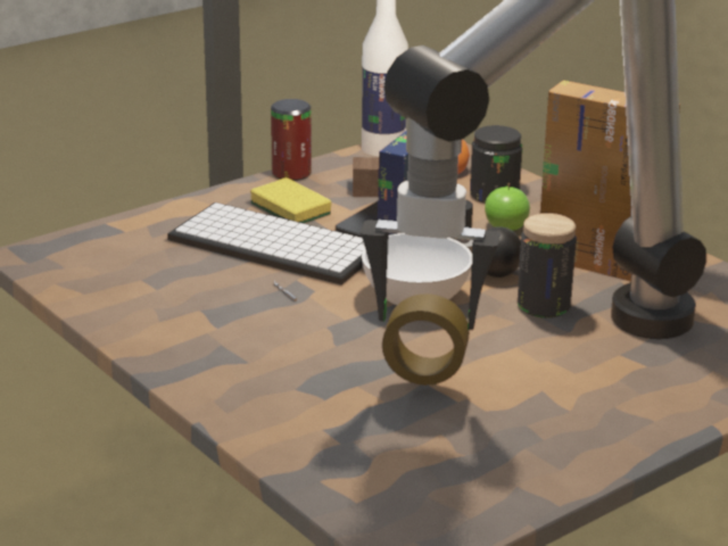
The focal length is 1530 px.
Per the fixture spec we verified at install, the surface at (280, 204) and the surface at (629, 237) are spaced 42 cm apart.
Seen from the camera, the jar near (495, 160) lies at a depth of 172 cm.
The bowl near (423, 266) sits 157 cm from the camera.
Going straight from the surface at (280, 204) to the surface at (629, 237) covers 42 cm.
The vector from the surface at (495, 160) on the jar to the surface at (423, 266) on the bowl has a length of 21 cm.
